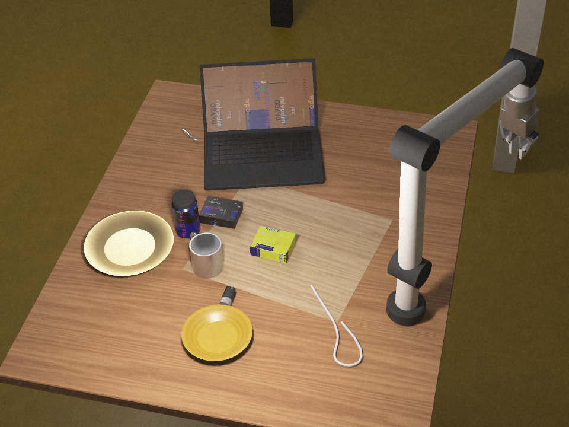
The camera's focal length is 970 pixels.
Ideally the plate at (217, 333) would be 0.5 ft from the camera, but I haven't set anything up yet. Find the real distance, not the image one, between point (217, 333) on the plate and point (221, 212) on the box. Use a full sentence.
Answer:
The direct distance between point (217, 333) on the plate and point (221, 212) on the box works out to 1.2 ft.
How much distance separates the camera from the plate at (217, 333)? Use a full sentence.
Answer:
In camera coordinates, the plate at (217, 333) has a depth of 7.1 ft.
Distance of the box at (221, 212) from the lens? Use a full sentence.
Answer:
The box at (221, 212) has a depth from the camera of 7.8 ft.
